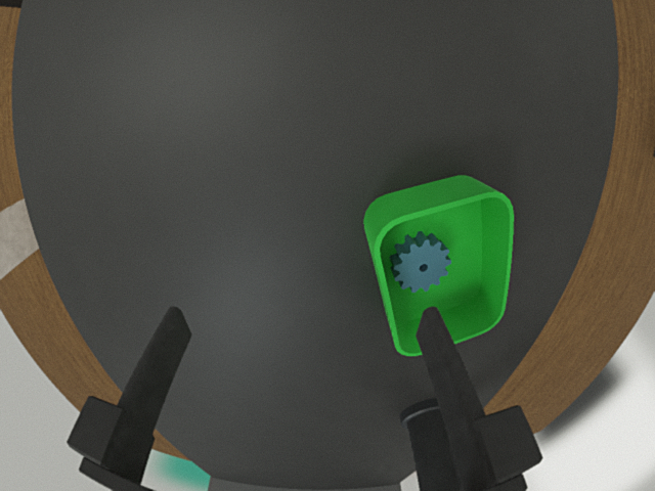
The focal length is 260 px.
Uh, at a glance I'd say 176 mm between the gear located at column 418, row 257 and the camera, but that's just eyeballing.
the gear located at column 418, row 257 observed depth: 211 mm
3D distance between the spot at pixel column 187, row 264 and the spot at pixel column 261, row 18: 226 mm
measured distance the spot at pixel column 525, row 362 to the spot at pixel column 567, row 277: 2176 mm
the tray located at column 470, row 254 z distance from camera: 232 mm
